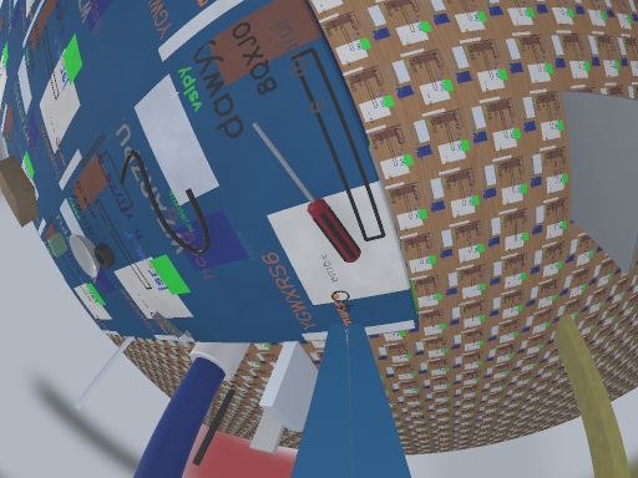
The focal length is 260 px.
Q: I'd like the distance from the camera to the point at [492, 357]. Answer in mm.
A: 1540
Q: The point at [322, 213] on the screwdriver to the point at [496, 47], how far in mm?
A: 1174
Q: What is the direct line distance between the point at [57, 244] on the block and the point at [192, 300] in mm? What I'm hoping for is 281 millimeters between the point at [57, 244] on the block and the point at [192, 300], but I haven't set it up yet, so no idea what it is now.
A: 409
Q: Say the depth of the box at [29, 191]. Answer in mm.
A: 338
